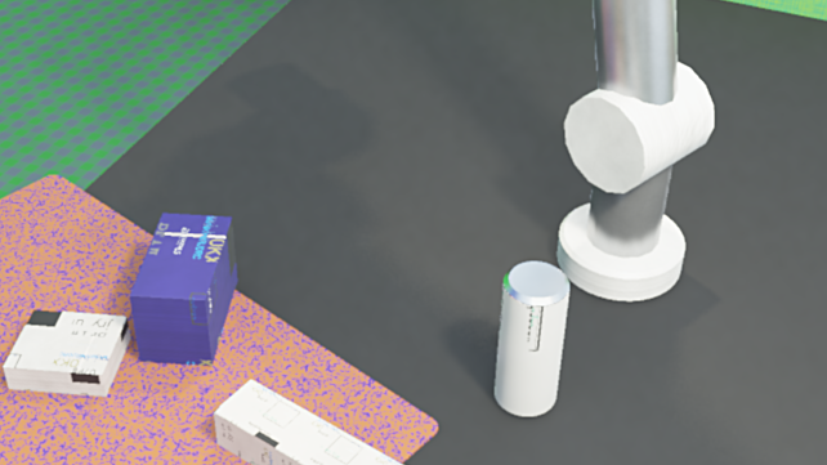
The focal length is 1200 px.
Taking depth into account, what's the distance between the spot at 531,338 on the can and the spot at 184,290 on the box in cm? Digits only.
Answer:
29.6
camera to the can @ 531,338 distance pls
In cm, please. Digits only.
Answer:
96.1
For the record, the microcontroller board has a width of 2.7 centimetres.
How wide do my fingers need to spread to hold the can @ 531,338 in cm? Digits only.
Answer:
5.2
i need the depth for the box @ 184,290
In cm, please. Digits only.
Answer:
101.2
